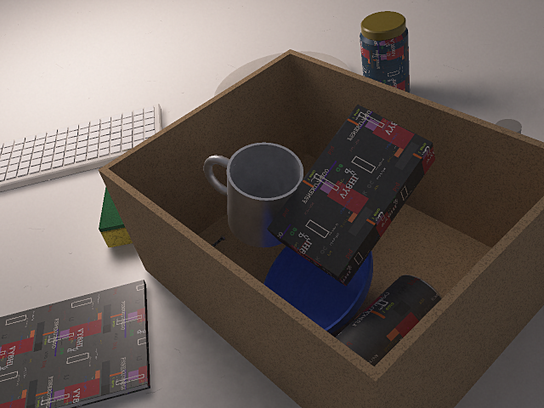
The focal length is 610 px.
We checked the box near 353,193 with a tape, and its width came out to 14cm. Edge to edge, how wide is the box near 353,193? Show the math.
Actual size = 14.0 cm (as stated)
So the width is 14.0 cm.
